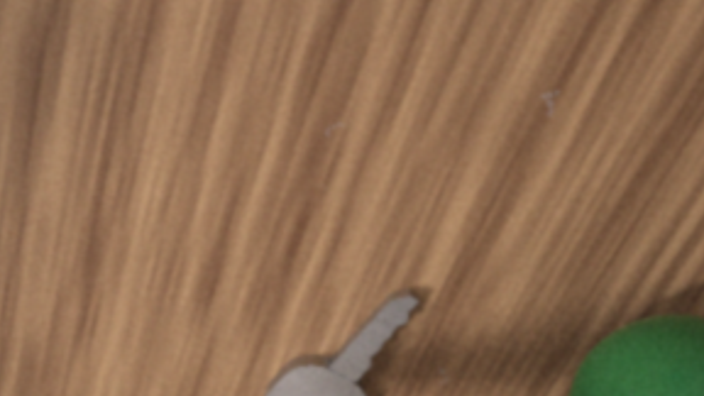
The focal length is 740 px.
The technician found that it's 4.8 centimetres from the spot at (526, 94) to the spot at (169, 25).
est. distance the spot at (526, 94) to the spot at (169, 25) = 4.8 centimetres
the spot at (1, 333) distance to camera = 11.7 centimetres
